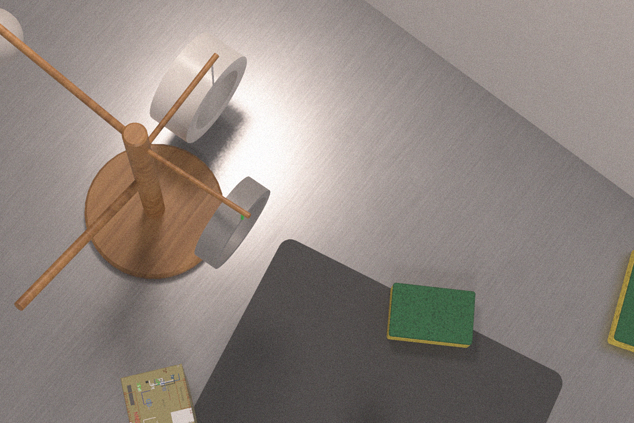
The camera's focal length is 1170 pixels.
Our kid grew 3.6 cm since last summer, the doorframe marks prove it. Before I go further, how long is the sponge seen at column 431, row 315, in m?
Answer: 0.09
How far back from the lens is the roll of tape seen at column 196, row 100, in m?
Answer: 1.21
